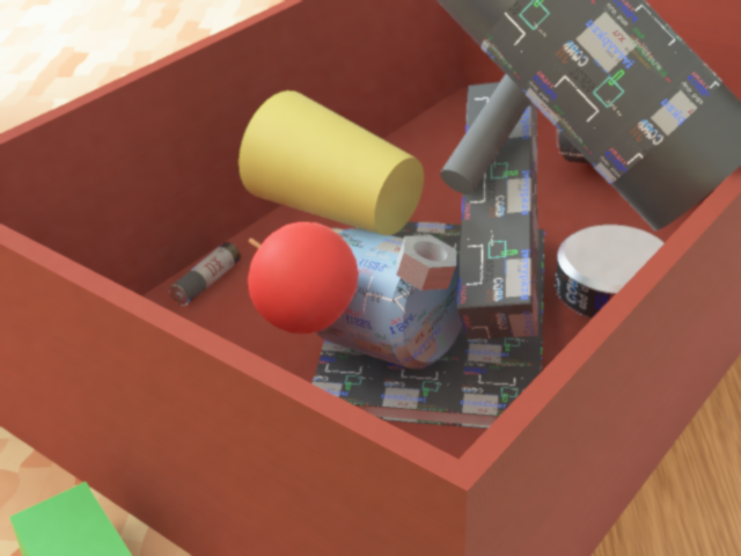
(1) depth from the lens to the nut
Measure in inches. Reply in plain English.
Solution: Its depth is about 24.1 inches.
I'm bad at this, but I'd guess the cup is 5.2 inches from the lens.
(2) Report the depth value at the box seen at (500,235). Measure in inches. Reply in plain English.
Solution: About 26.3 inches.
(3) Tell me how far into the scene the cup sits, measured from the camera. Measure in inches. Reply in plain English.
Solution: Close to 26.4 inches.
